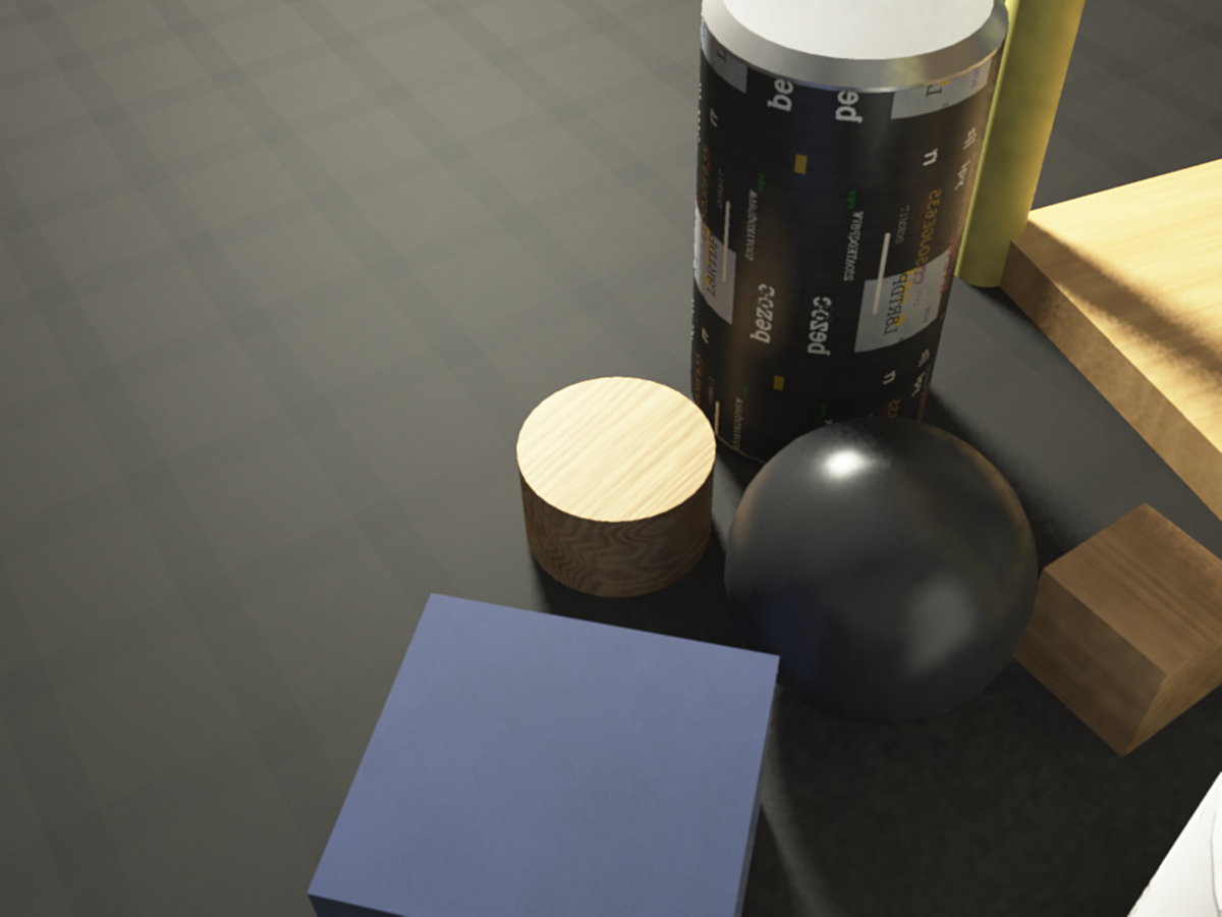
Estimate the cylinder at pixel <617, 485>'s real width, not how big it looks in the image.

roughly 4.6 centimeters

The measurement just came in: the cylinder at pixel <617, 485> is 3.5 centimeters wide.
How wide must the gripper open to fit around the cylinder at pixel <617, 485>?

3.5 centimeters wide.

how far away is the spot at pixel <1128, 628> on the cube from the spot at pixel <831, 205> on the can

Straight line: 8.4 centimeters.

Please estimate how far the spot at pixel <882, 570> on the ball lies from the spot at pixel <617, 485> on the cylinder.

Straight line: 6 centimeters.

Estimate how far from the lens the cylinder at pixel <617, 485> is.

That's 23.3 centimeters.

